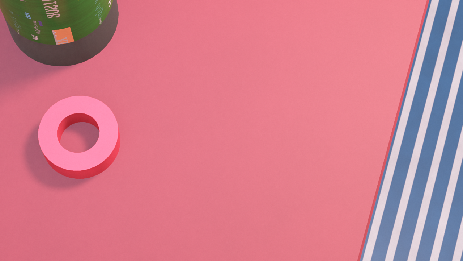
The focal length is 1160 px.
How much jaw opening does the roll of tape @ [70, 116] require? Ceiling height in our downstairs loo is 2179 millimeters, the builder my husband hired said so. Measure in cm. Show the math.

Depth ≈ 86.7 cm
Opposite edges: (41, 151), (117, 123)
Span in the image = √((117 - 41)² + (151 - 123)²) = 81 px
Actual span = depth × span in the image / focal length = 86.7 × 81 / 1160 = 6.1 cm
